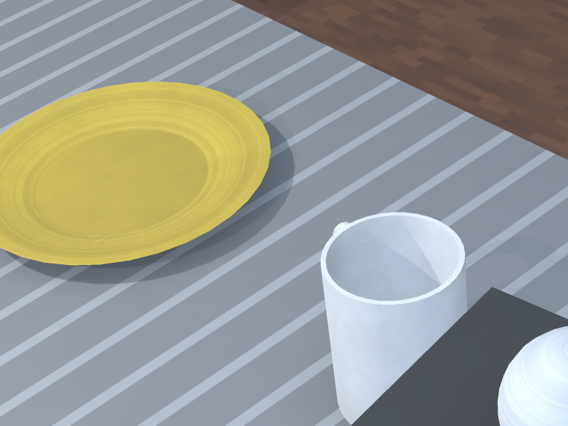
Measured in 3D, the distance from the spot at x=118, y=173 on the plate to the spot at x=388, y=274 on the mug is 0.298 meters.
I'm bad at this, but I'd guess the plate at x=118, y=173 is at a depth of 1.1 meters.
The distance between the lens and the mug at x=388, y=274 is 0.81 meters.
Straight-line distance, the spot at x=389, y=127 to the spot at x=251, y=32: 0.201 meters.
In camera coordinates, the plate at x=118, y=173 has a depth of 1.03 meters.
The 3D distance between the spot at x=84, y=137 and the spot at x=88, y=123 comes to 0.014 meters.
